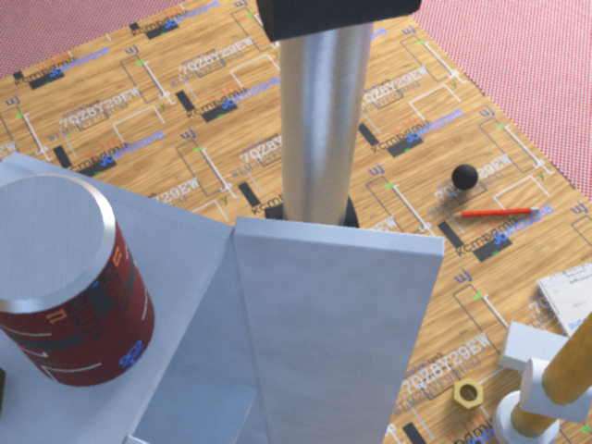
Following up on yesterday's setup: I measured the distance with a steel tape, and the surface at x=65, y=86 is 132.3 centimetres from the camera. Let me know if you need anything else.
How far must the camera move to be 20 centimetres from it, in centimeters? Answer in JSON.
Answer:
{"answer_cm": 112.3}
